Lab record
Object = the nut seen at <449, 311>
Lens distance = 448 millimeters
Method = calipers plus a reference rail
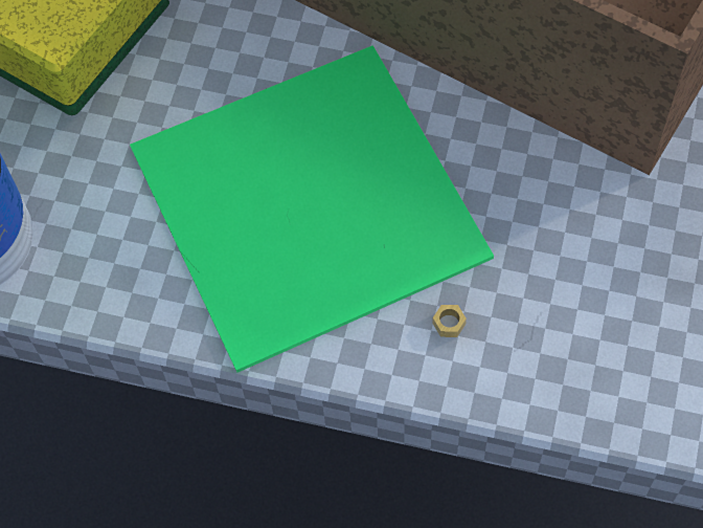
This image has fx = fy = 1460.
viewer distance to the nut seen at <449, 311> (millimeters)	448
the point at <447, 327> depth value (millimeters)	443
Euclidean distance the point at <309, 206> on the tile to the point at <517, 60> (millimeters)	81
